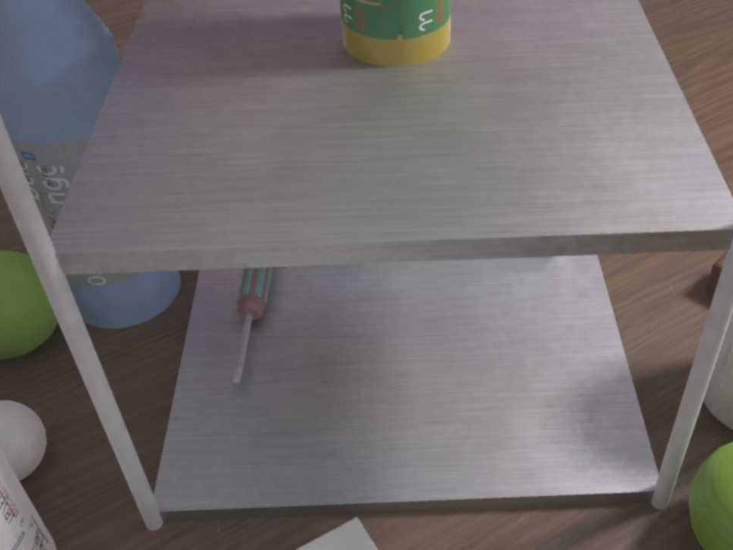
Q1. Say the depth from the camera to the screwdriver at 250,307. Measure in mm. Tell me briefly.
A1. 571 millimeters.

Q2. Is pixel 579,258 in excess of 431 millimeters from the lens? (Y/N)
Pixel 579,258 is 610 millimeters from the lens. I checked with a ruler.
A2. Y

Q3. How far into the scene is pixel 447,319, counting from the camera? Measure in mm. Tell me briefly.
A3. The camera is 575 millimeters from pixel 447,319.

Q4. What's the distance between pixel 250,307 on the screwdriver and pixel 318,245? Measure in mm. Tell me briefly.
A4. Straight line: 231 millimeters.

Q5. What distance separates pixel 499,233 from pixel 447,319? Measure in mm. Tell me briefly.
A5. 231 millimeters

